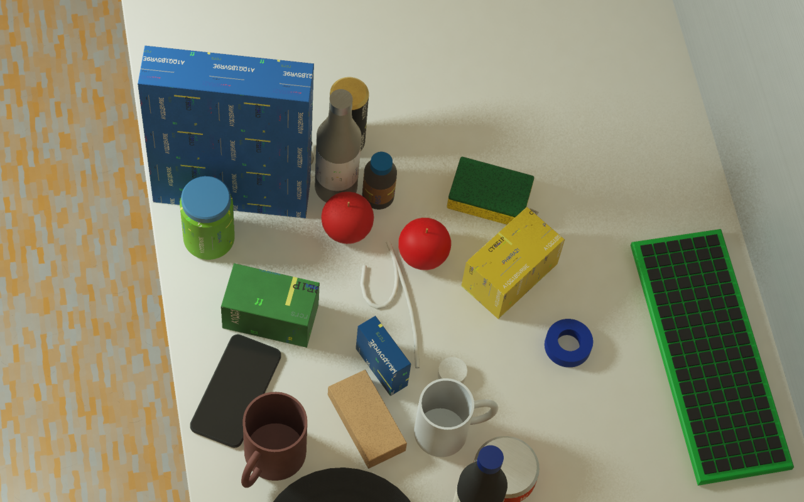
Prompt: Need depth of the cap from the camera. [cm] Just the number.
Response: 241

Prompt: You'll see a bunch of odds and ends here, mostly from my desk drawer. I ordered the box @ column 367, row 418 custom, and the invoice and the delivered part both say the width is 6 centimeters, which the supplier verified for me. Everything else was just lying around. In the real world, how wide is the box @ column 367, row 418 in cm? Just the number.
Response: 6

